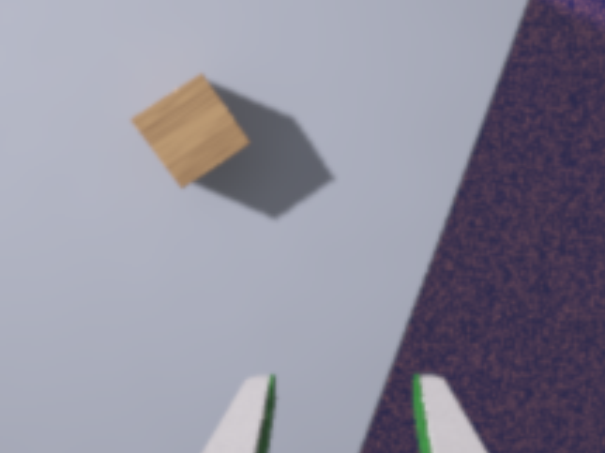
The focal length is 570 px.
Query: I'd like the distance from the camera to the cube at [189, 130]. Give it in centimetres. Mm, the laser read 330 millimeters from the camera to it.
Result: 33 centimetres
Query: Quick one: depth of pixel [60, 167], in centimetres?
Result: roughly 37.2 centimetres
